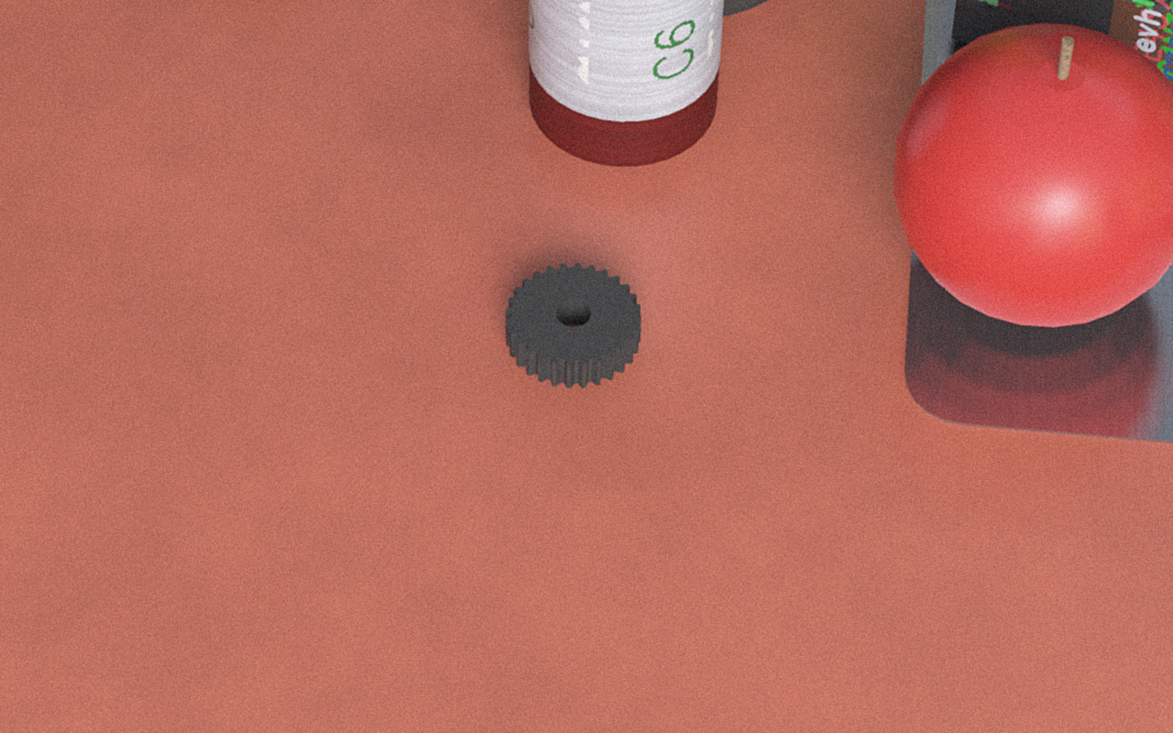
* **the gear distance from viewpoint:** 82 centimeters
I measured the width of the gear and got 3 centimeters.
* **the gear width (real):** 3 centimeters
